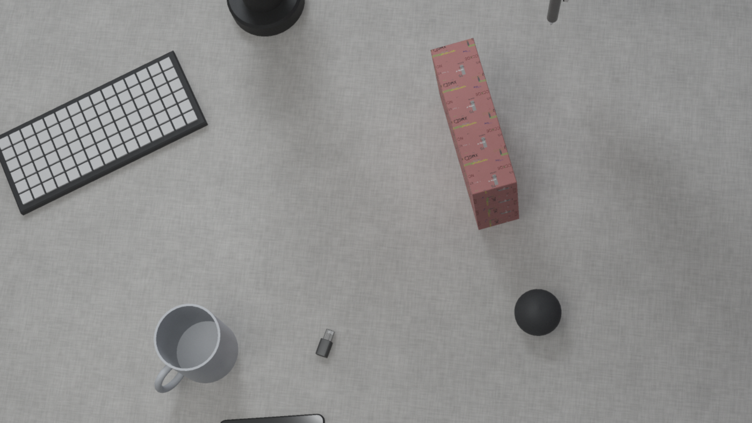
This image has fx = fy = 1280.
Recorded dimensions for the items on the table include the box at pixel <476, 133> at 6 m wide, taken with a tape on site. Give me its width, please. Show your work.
6 m can't be right, so I'll go by the picture.
Distance ~ 164.0 cm
Edges: (452, 140), (499, 127)
Span in pixels = sqrt((499 - 452)**2 + (140 - 127)**2) = 49 px
Physical span = distance * span in pixels / focal length = 164.0 * 49 / 1280 = 6.3 cm
